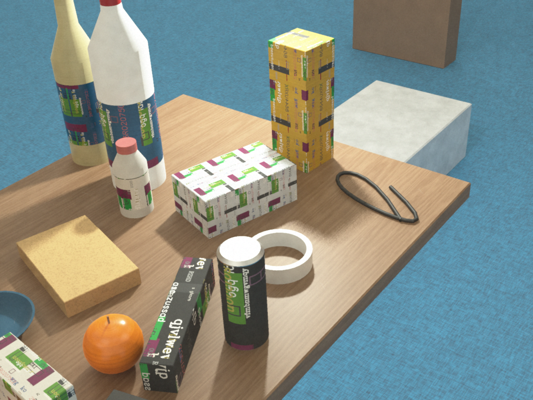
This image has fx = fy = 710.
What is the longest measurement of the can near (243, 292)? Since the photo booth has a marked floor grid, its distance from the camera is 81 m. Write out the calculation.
81 m can't be right, so I'll go by the picture.
Depth ≈ 80.9 cm
Opposite edges: (238, 236), (249, 350)
Span in the image = sqrt((249 - 238)^2 + (350 - 236)^2) = 115 px
Physical span = depth * span in the image / focal length = 80.9 * 115 / 710 = 13.1 cm
